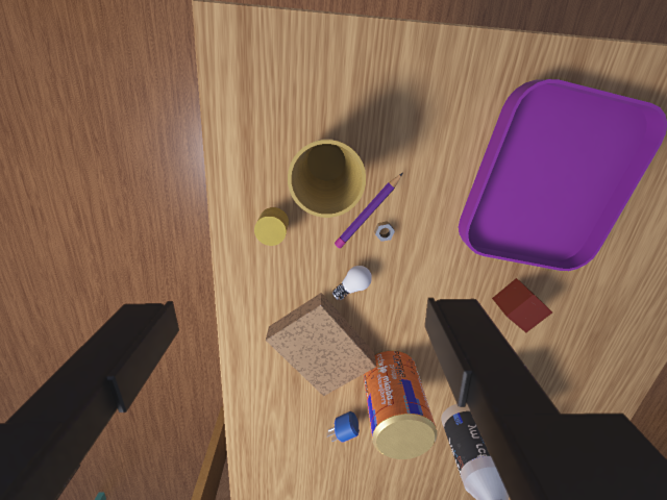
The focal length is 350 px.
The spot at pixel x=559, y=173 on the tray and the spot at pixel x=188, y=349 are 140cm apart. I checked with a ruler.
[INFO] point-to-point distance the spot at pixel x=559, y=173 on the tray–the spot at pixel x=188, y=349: 140cm
